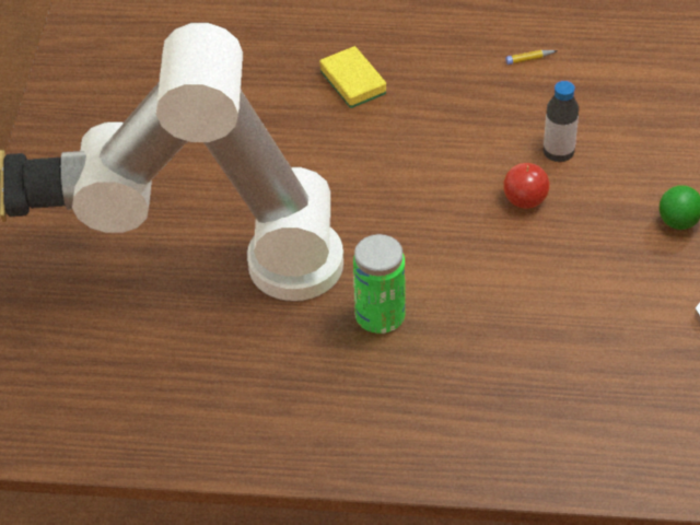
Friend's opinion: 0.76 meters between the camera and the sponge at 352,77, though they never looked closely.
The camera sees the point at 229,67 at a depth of 2.25 meters.
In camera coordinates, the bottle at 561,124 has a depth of 2.62 meters.
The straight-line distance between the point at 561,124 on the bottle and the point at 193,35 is 0.65 meters.
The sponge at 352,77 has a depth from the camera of 2.79 meters.
